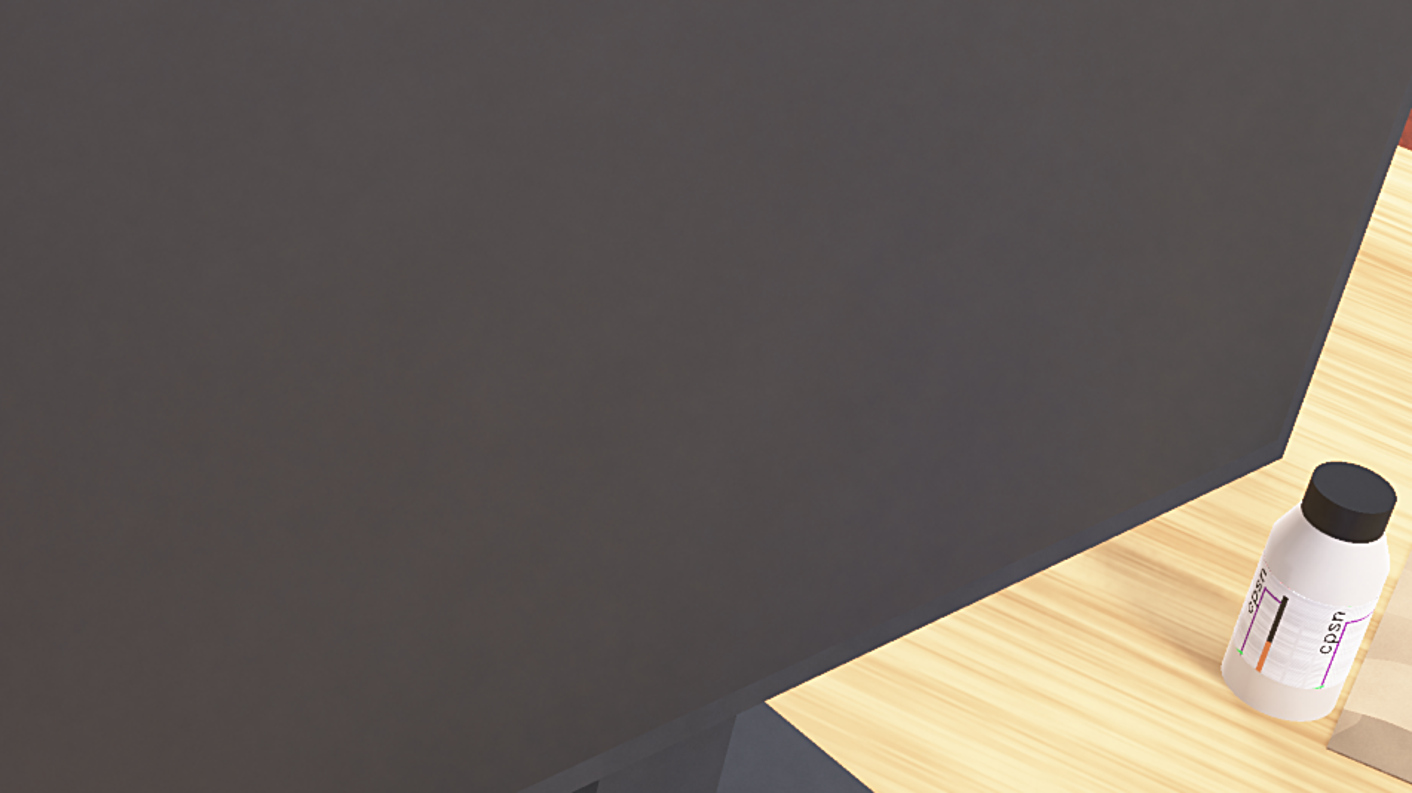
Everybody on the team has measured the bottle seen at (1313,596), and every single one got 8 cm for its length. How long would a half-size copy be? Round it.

4 cm.

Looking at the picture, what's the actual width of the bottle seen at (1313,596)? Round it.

Approximately 4 cm.

